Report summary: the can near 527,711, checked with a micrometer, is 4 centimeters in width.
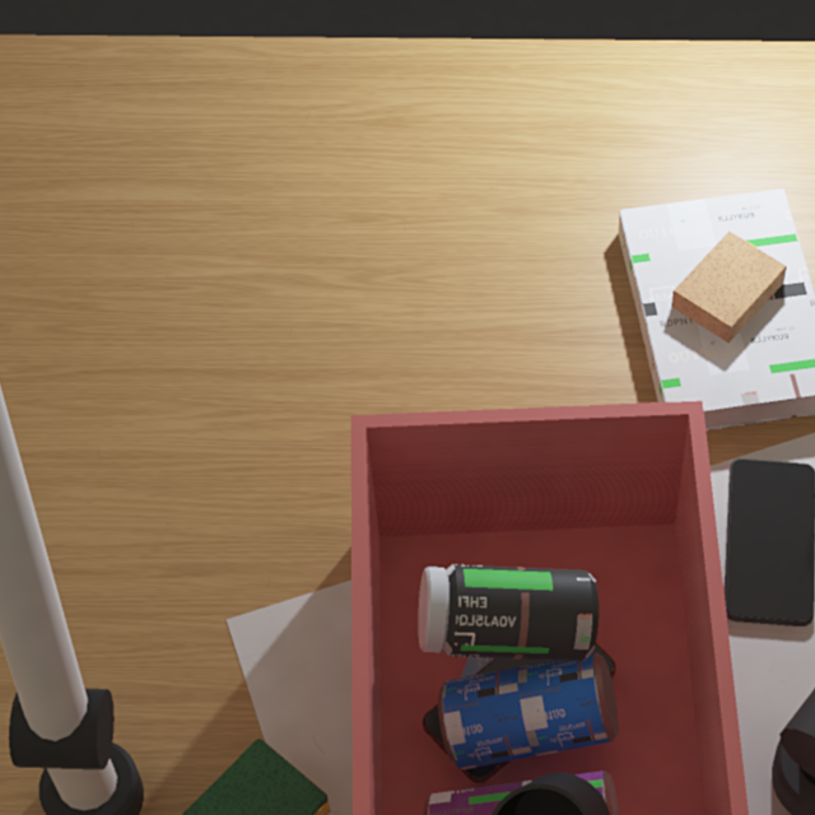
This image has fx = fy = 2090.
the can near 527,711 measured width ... 4 centimeters.
